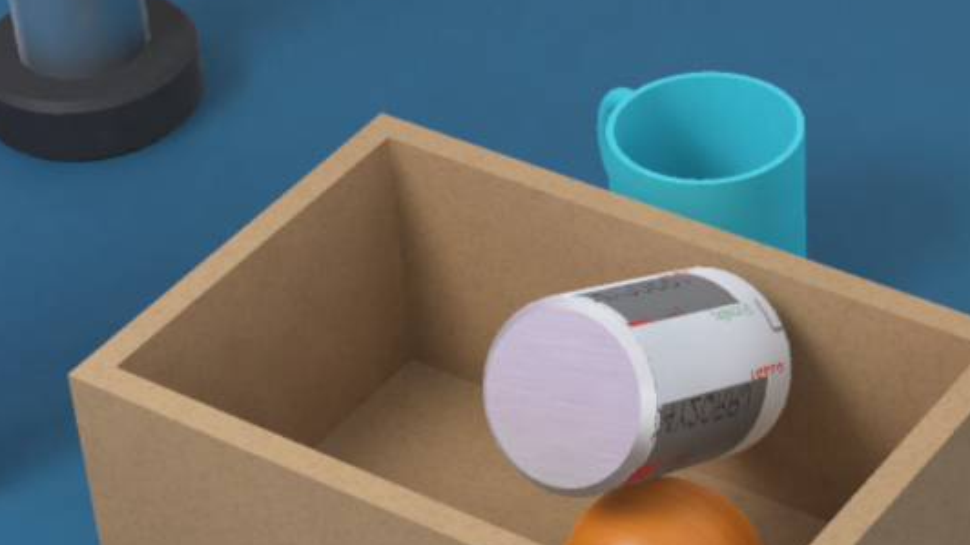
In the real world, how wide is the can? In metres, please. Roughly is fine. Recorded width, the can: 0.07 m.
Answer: 0.07 m
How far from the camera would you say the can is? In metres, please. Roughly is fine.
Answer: 1.11 m
